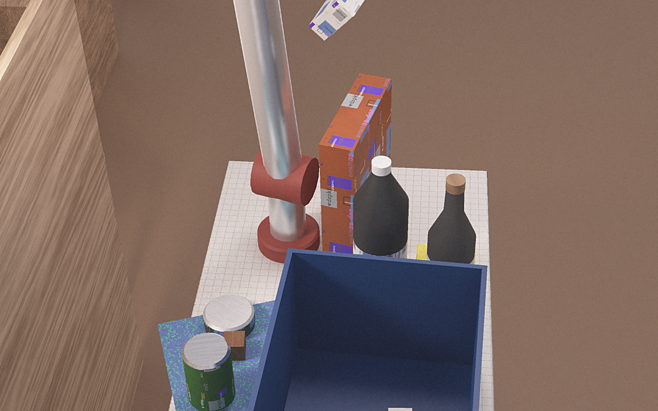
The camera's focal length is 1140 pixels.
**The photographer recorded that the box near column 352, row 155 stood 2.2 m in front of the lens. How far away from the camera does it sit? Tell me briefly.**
Depth: 2.2 m.

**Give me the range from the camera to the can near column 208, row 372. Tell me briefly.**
The camera is 2.07 m from the can near column 208, row 372.

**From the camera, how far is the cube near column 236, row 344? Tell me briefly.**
2.22 m from the camera.

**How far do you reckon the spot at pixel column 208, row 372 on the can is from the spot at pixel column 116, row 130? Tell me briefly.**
I get 2.18 m.

